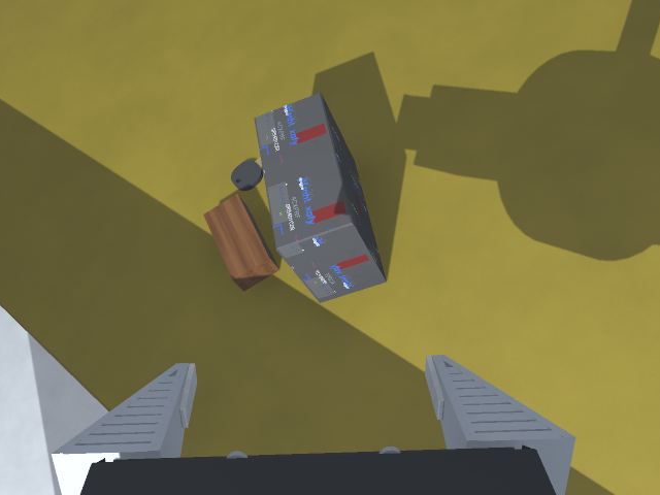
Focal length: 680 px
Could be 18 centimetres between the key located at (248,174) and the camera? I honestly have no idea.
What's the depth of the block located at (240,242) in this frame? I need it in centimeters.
41.2 centimetres
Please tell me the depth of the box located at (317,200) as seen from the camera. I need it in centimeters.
34.3 centimetres
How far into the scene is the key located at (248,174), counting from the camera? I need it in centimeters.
45.3 centimetres
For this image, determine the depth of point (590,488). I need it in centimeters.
30.9 centimetres
